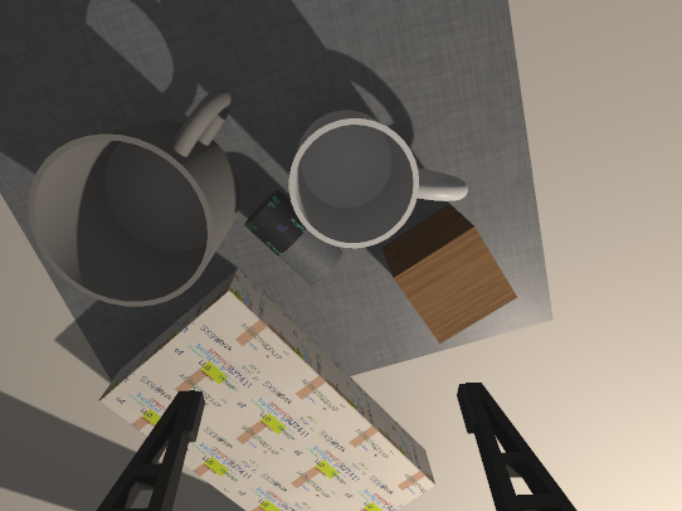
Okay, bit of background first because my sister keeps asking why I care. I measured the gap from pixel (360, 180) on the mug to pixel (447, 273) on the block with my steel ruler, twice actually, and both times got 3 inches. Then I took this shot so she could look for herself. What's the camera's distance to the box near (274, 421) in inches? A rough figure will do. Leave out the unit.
12
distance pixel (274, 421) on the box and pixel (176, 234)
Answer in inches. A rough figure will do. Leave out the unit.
5
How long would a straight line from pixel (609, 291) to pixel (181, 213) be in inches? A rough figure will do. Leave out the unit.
11
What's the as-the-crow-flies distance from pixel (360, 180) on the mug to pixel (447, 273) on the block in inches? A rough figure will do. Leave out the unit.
3
